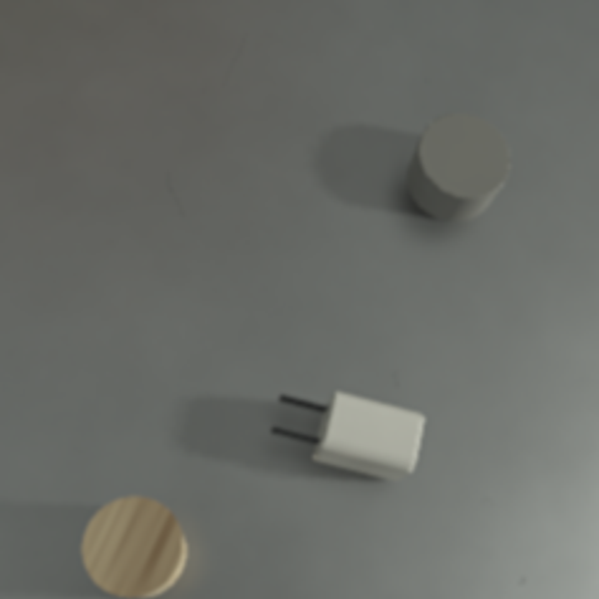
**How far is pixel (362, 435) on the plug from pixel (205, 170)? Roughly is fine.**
5 in.

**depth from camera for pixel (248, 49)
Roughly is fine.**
15 in.

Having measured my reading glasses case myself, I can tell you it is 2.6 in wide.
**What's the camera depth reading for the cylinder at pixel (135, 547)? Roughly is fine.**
10 in.

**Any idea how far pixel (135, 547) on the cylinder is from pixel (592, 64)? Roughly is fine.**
12 in.

